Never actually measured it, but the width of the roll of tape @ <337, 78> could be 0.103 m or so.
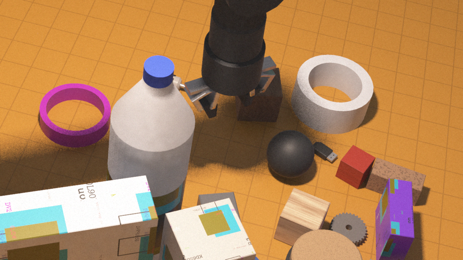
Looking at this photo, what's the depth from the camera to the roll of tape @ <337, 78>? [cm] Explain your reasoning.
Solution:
Real size ≈ 10.5 cm
Edge pixels: (295, 82), (368, 106)
Apparent size = √((368 − 295)² + (106 − 82)²) = 77 px
Focal length ≈ 980 px
Depth = focal length × real size / apparent size = 980 × 10.5 / 77 = 133.6 cm
